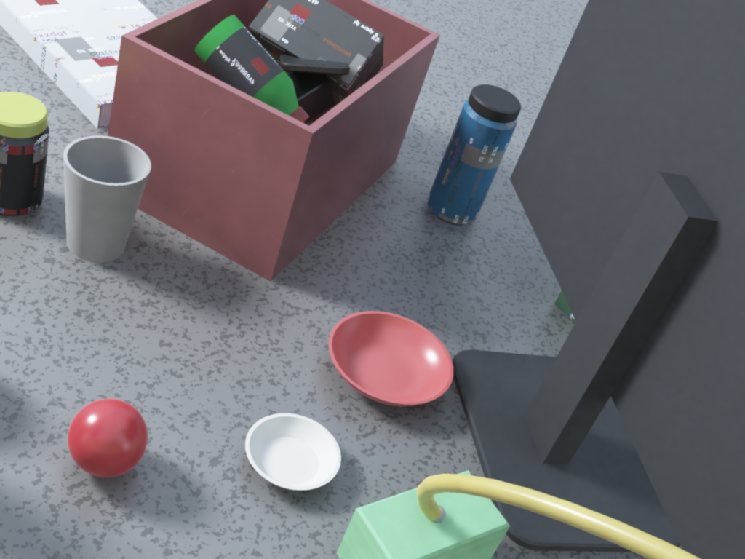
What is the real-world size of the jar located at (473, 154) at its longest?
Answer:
16 centimeters
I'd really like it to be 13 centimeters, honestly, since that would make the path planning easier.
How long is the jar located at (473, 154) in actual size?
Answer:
16 centimeters
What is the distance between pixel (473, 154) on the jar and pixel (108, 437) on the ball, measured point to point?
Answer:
52 centimeters
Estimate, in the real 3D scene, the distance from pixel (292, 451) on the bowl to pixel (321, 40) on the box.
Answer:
44 centimeters
